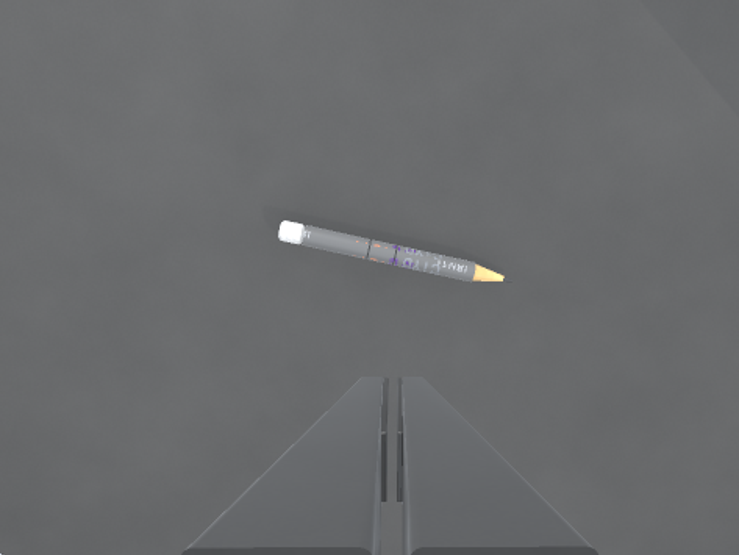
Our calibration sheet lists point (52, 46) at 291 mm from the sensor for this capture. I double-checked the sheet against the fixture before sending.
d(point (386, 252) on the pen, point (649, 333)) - 108 mm
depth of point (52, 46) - 291 mm
